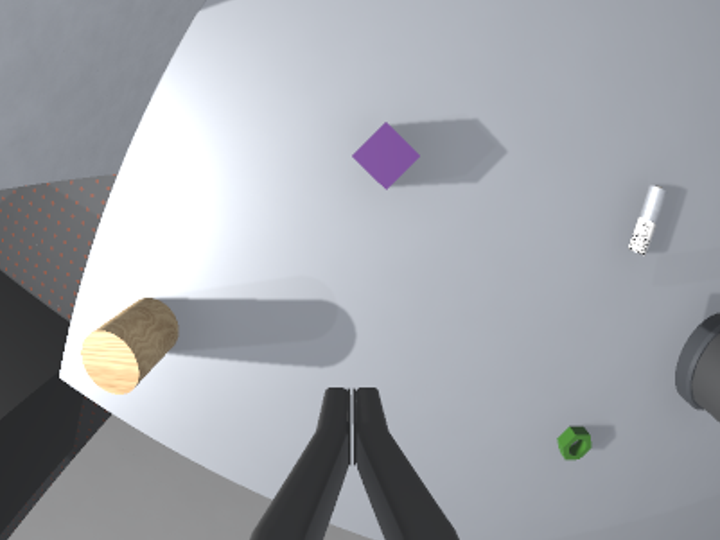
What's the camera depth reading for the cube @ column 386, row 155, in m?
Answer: 0.234 m.
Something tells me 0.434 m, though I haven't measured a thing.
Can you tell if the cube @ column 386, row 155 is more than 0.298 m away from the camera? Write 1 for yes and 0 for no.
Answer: 0
